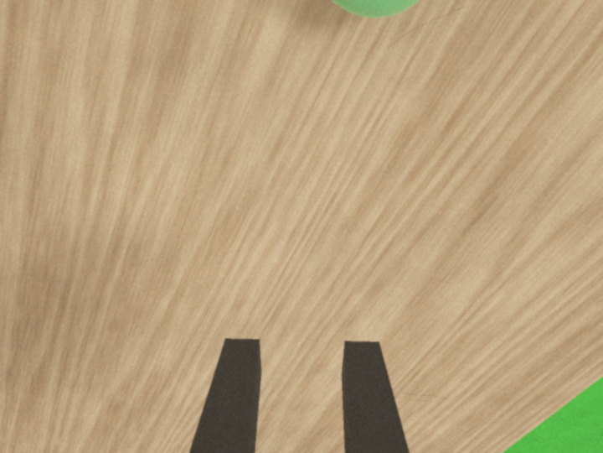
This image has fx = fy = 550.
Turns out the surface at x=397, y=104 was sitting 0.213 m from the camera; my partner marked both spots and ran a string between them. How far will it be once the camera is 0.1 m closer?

0.113 m

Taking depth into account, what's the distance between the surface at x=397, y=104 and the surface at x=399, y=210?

0.053 m

